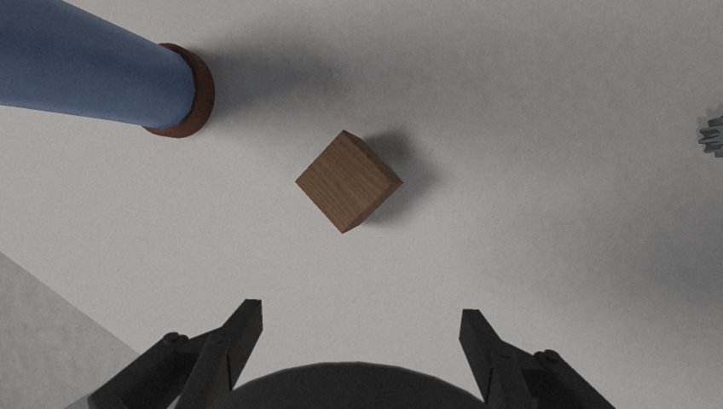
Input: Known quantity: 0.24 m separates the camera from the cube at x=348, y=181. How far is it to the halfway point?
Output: 0.12 m.
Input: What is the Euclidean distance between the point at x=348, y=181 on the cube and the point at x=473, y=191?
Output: Roughly 0.105 m.
